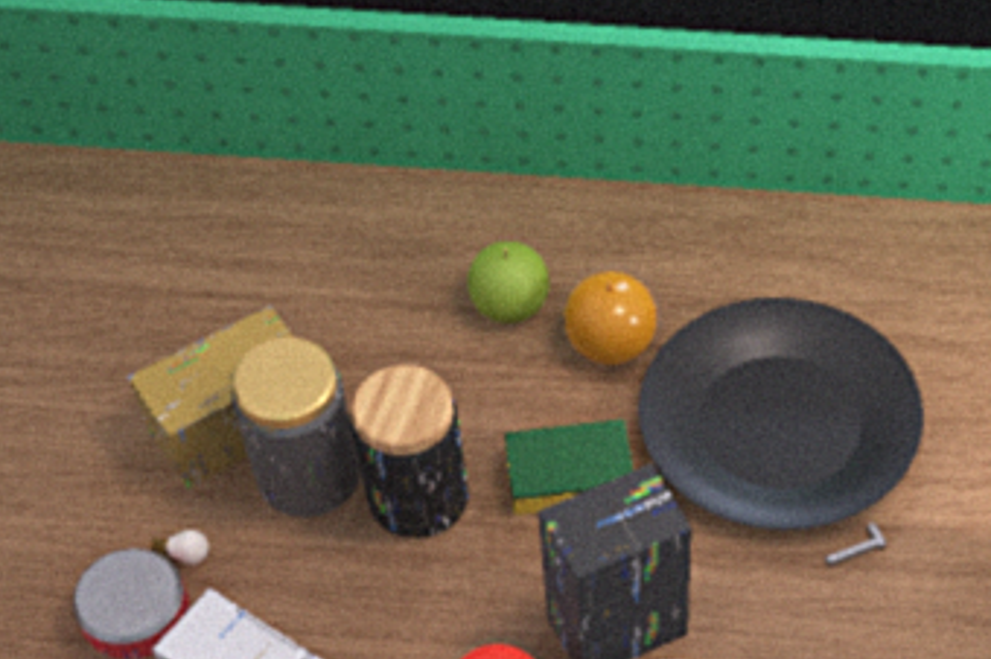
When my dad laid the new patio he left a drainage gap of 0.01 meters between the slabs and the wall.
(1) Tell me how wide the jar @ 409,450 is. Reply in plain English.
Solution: Measured across, the jar @ 409,450 comes to 0.08 meters.
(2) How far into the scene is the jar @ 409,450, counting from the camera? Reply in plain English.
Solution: Seen from the camera, the jar @ 409,450 lies at a depth of 1.49 meters.
